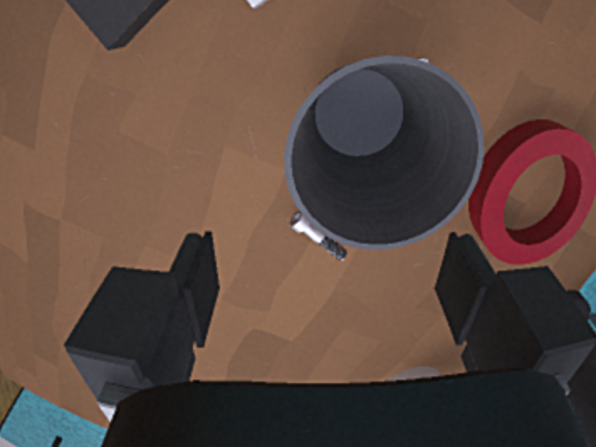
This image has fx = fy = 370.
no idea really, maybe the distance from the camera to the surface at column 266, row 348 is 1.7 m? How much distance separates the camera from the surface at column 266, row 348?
0.344 m.

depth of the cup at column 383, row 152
0.231 m.

